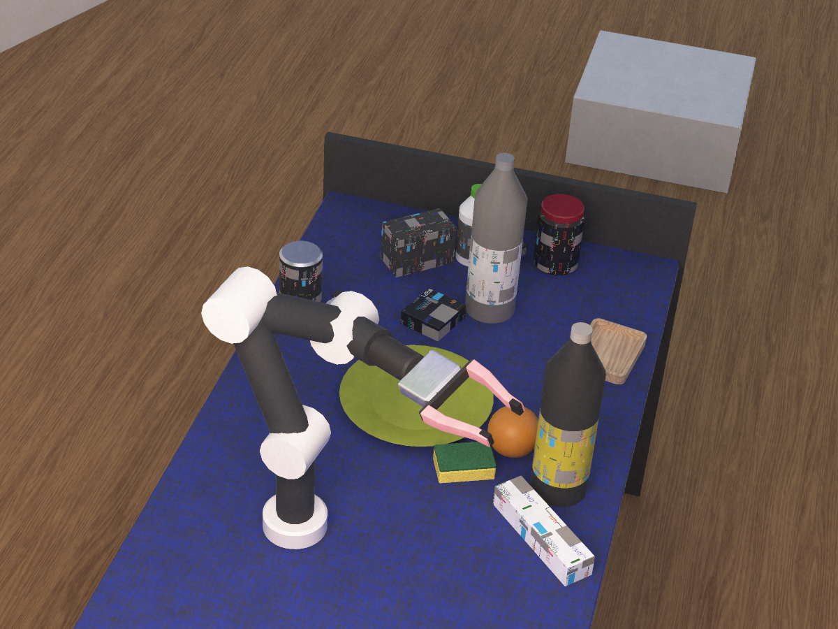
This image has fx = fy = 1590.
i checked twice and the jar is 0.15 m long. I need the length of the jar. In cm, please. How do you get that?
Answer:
Physical size = 15.0 cm (from the question)
There's nothing to calculate: the length is 15.0 cm.
